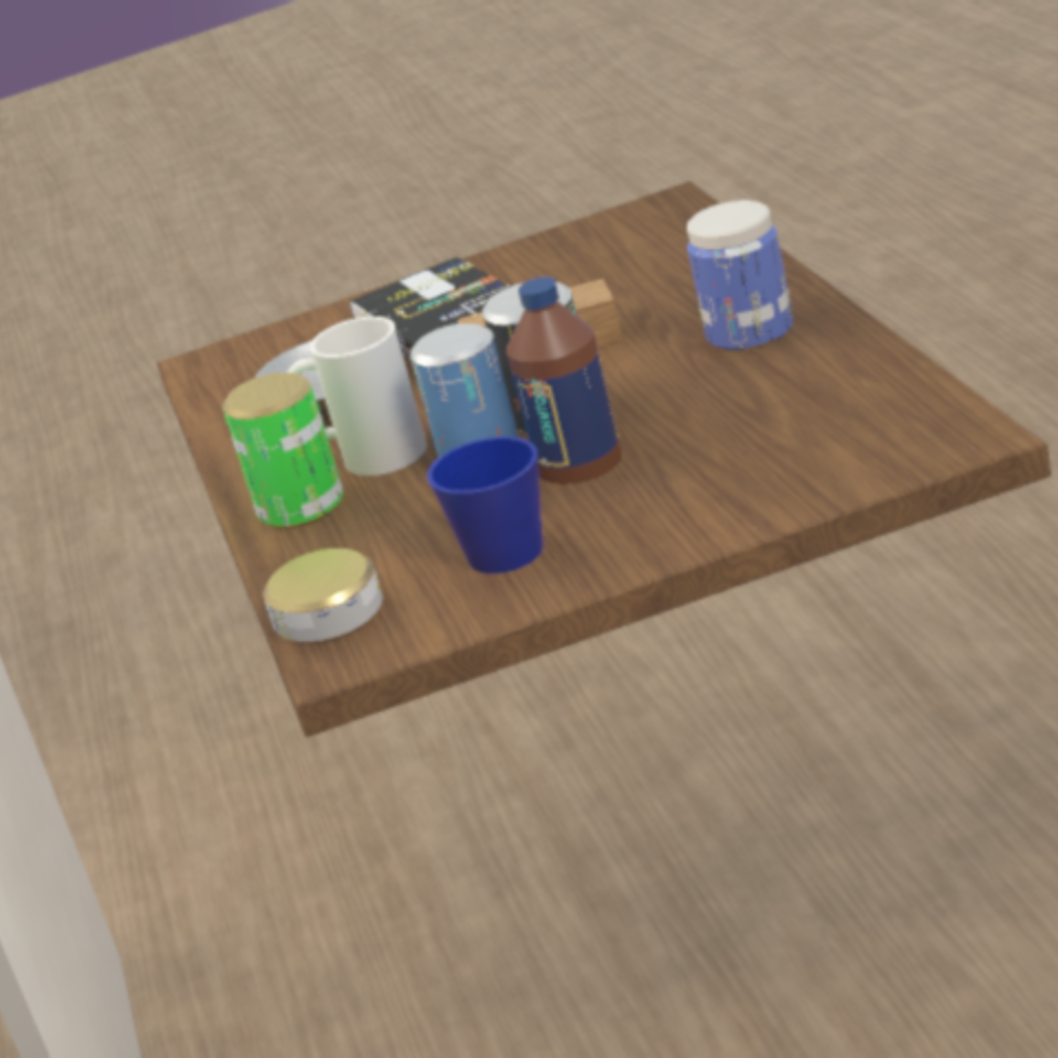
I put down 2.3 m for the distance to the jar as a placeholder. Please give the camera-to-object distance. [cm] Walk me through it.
Real size ≈ 7.1 cm
Endpoints: (695, 285), (781, 267)
Size in pixels = √((781 - 695)² + (285 - 267)²) = 88 px
Focal length ≈ 2150 px
Depth = focal length · real size / size in pixels = 2150 · 7.1 / 88 = 173.5 cm
